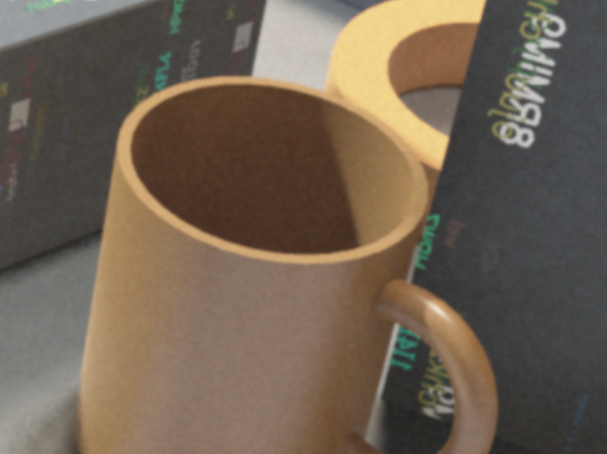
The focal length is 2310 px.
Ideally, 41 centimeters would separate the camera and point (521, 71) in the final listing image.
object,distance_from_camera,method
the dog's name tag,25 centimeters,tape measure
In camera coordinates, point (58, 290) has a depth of 64 centimeters.
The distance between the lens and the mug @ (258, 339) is 53 centimeters.
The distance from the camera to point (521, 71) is 56 centimeters.
